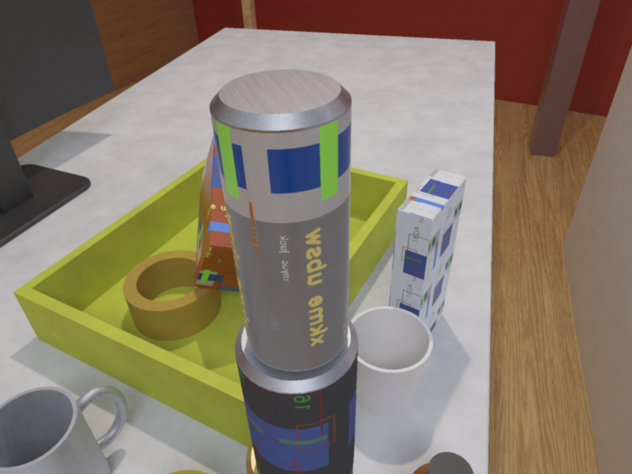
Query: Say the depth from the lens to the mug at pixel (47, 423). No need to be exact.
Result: 42 cm
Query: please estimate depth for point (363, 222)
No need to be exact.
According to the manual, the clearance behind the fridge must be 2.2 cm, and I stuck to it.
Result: 74 cm
